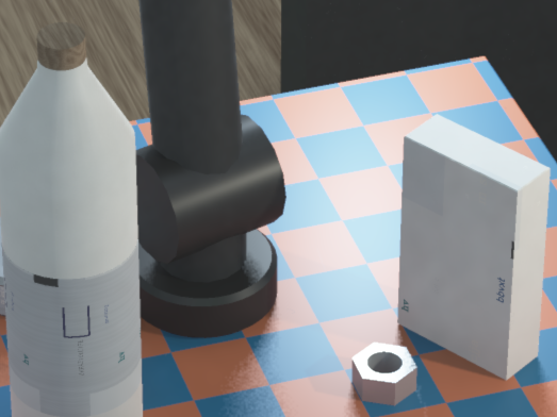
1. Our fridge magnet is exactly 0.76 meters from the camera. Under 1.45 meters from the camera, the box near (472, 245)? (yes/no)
No
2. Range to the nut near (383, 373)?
2.26 meters
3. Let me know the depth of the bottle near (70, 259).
2.08 meters
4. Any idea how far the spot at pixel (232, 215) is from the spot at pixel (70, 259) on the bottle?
0.19 meters
